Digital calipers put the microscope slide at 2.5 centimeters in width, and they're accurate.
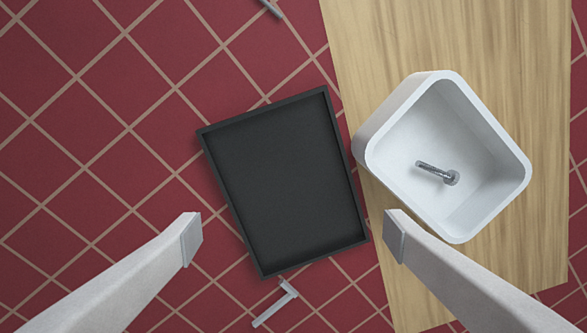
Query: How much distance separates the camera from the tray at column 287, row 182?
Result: 25 centimeters
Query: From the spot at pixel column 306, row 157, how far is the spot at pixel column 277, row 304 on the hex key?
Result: 15 centimeters
